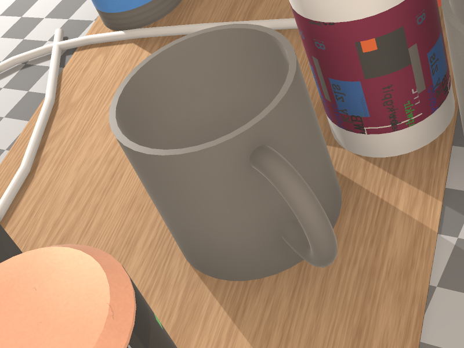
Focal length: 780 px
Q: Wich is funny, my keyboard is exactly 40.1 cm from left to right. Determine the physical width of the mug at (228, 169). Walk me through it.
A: Depth: about 32.1 cm
Opposite edges: (145, 187), (320, 129)
Apparent size = sqrt((320 - 145)^2 + (187 - 129)^2) = 184 px
Actual size = depth * apparent size / focal length = 32.1 * 184 / 780 = 7.6 cm
